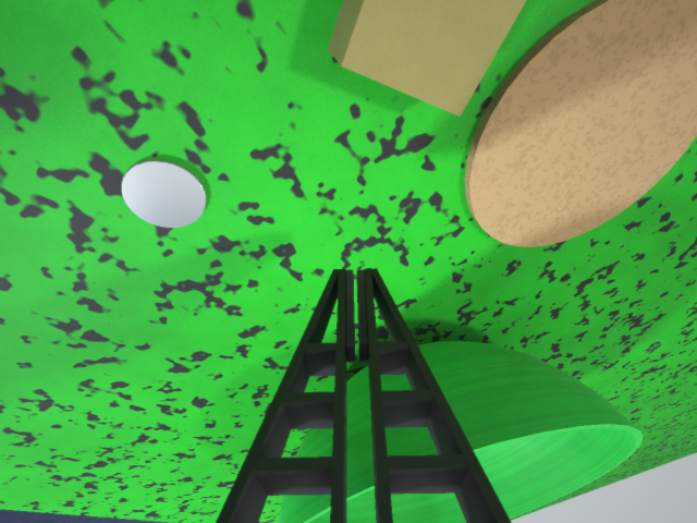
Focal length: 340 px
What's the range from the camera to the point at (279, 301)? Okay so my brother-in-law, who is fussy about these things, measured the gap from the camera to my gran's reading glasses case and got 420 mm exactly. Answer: About 154 mm
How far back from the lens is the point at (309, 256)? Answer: About 141 mm
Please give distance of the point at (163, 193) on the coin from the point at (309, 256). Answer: About 57 mm
